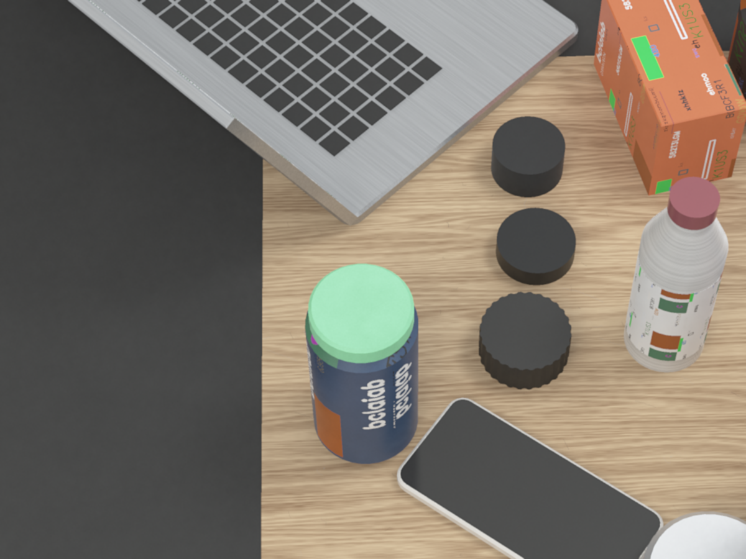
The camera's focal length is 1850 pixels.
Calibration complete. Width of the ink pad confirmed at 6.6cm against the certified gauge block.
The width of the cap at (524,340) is 6cm.
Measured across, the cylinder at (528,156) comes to 5cm.
